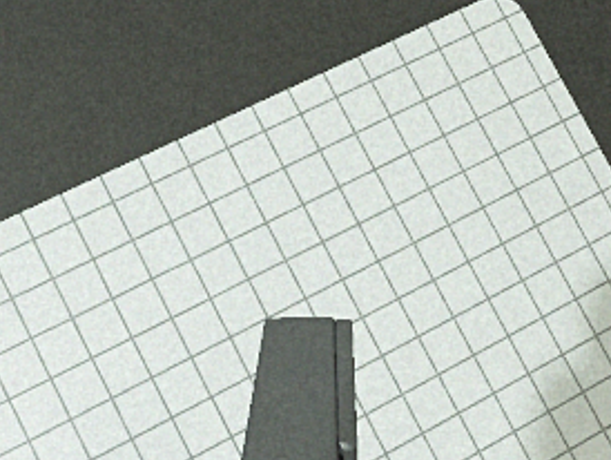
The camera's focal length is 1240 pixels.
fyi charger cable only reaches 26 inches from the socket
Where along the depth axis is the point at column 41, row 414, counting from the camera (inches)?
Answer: Roughly 15.8 inches.
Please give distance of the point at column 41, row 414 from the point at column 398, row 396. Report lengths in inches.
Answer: Roughly 4.7 inches.
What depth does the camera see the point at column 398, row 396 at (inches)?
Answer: Roughly 16.7 inches.
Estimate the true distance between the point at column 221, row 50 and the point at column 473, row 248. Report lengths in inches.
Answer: Roughly 4.5 inches.
